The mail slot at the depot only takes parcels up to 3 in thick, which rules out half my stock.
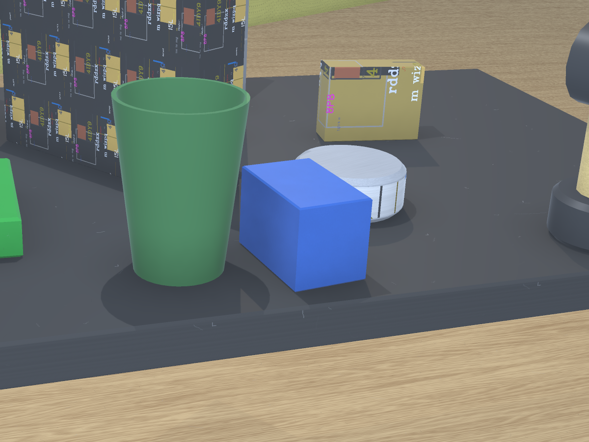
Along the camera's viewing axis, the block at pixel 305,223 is 25 in out.
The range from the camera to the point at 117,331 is 23 in.
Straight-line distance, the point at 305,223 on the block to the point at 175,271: 3 in.
